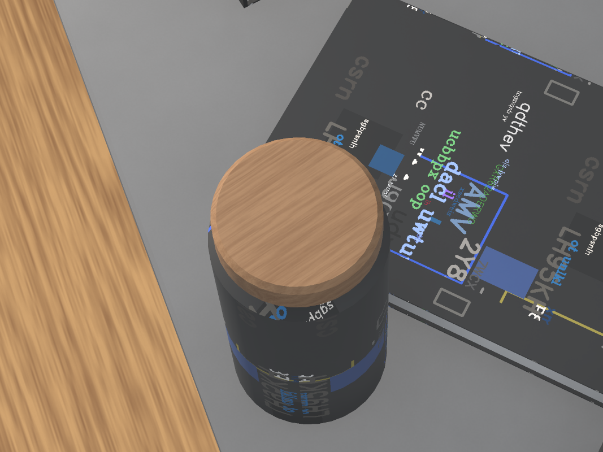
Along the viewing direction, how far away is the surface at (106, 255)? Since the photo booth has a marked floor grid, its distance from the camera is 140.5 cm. 140.5 cm
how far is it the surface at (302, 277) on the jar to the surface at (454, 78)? Around 16.3 cm
